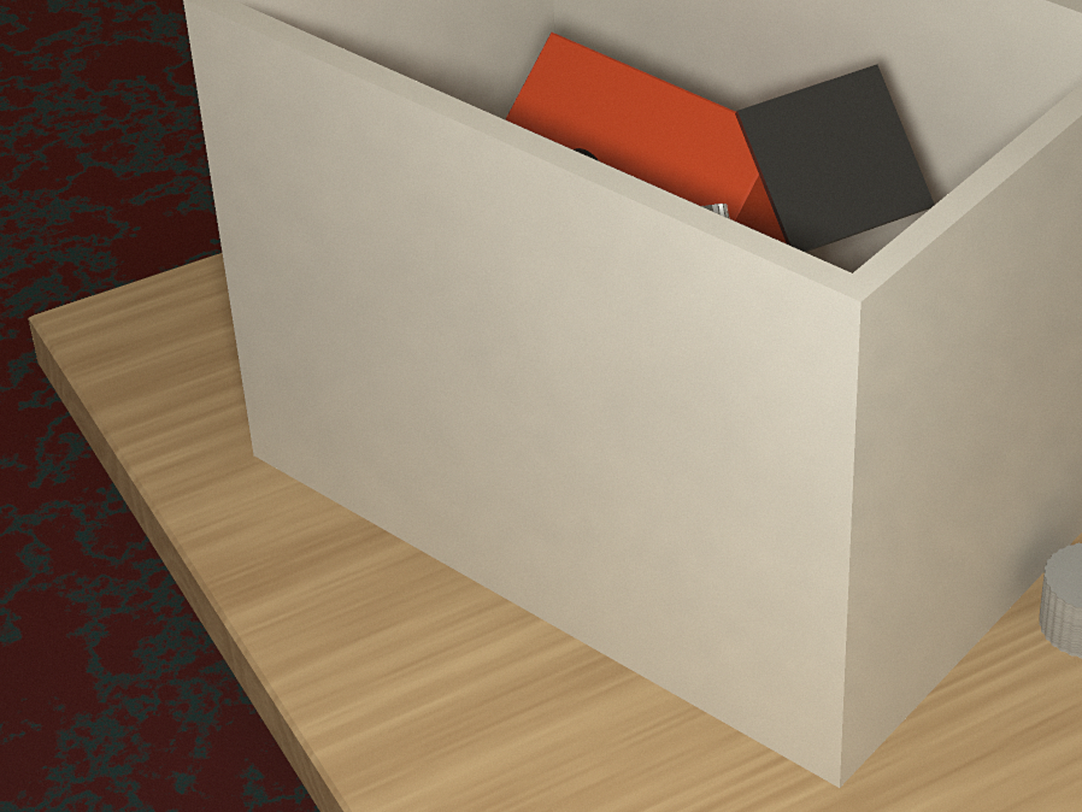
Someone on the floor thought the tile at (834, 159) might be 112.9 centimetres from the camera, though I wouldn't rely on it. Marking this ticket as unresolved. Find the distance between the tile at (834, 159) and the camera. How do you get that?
True size ≈ 5.7 cm
Opposite edges: (764, 187), (904, 131)
Size in the image = √((904 - 764)² + (187 - 131)²) = 151 px
Focal length ≈ 2430 px
Distance from the camera = focal length · true size / size in the image = 2430 · 5.7 / 151 = 91.7 cm
